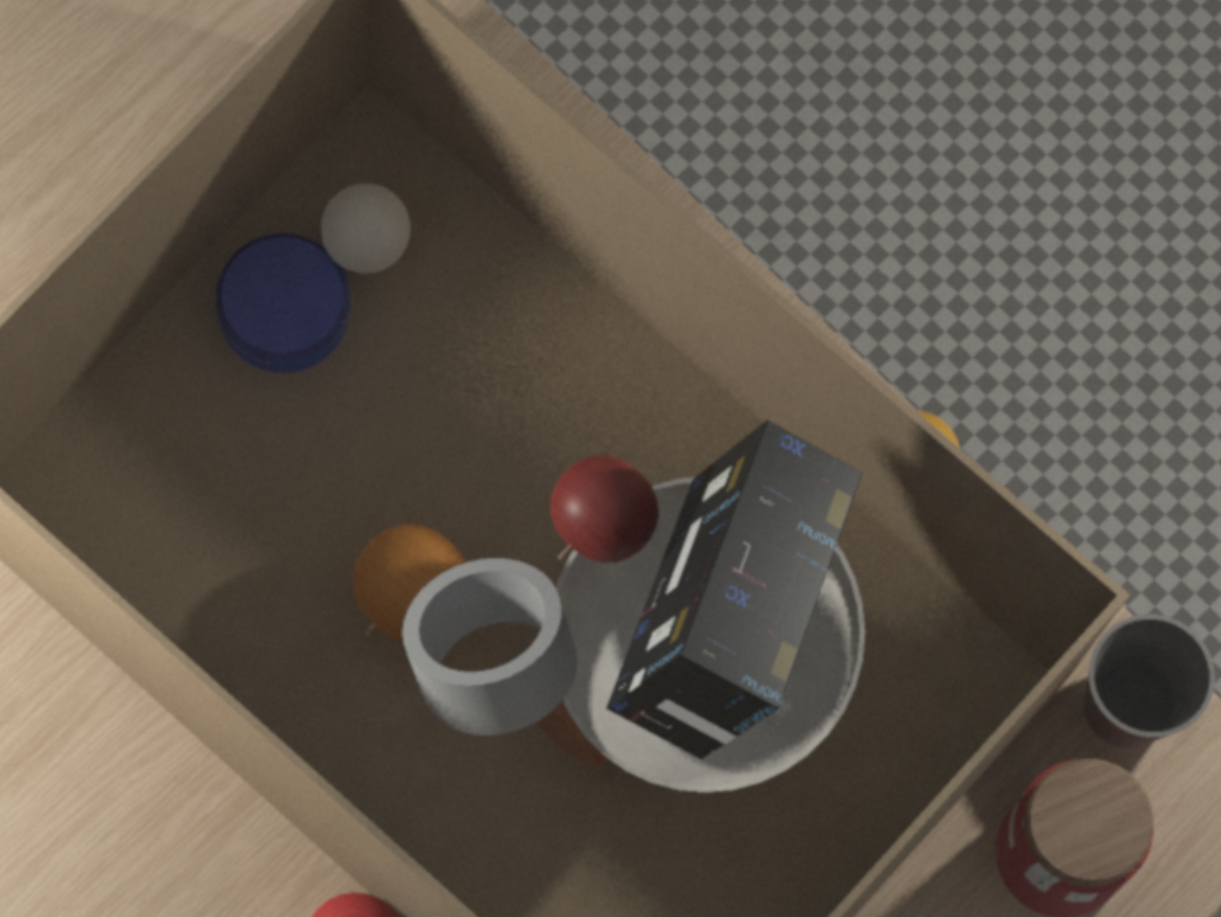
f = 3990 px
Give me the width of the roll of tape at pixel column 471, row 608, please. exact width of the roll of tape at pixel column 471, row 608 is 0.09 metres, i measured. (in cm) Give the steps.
True size ≈ 9.0 cm (your figure)
So the width is 9.0 cm.
